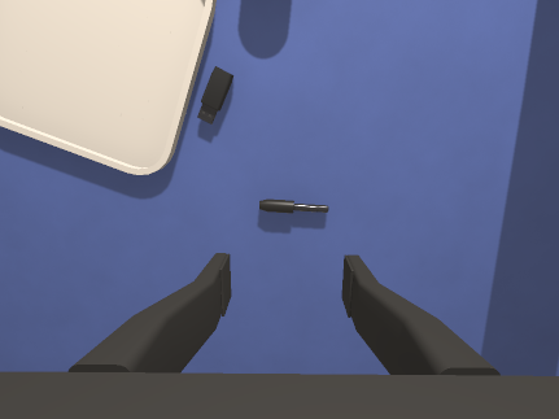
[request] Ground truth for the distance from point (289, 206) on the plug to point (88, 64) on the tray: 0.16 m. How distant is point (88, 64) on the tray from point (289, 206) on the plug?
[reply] 0.16 m
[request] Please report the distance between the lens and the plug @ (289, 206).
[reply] 0.226 m
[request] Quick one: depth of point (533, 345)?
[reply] 0.265 m
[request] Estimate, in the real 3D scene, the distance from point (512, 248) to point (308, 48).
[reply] 0.215 m
